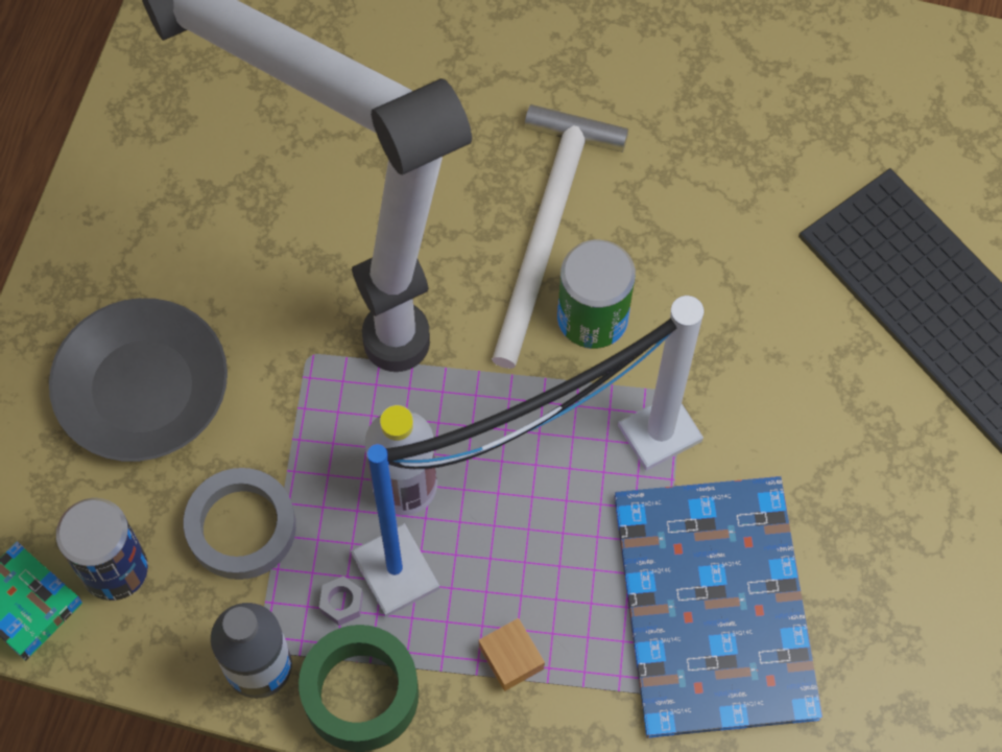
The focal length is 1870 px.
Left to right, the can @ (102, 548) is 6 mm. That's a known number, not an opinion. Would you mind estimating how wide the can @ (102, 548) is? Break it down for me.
6 mm can't be right, so I'll go by the picture.
Depth ≈ 173.3 cm
Opposite edges: (72, 567), (133, 531)
Apparent span = √((133 - 72)² + (567 - 531)²) = 71 px
Physical span = depth × apparent span / focal length = 173.3 × 71 / 1870 = 6.6 cm
